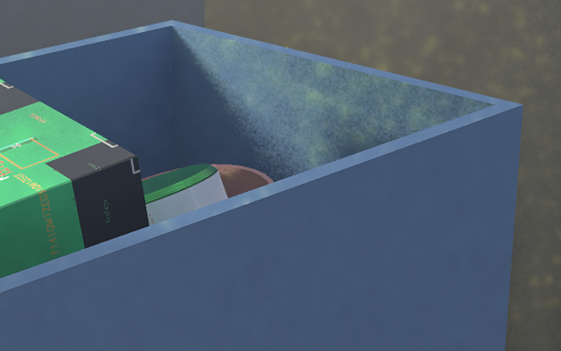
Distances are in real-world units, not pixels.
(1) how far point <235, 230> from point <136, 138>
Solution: 356 mm
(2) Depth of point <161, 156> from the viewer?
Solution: 1087 mm
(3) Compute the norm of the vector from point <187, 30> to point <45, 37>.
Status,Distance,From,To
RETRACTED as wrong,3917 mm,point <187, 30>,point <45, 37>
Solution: 3696 mm
